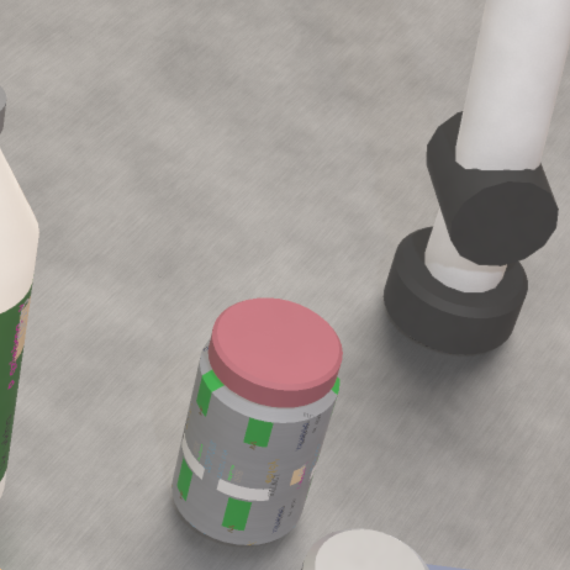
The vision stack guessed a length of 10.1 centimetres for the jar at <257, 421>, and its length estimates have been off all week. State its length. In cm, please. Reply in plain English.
About 12 cm.
